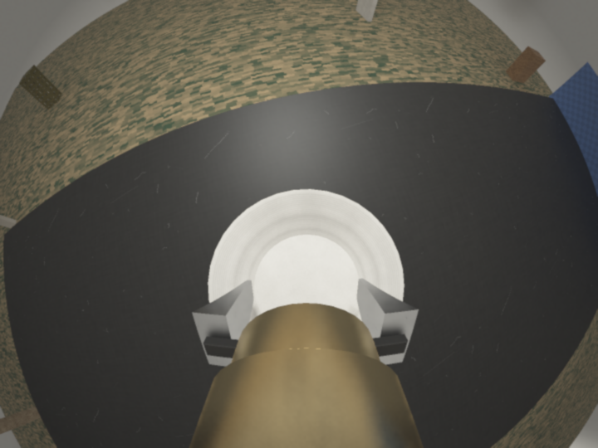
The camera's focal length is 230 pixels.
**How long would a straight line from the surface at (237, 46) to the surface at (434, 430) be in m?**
1.965m

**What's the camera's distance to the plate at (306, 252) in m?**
0.177m

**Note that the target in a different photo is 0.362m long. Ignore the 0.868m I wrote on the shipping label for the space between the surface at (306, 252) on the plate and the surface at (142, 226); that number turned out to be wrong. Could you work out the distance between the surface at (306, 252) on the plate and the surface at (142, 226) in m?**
0.15m

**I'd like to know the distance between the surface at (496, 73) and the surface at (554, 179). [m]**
2.529m

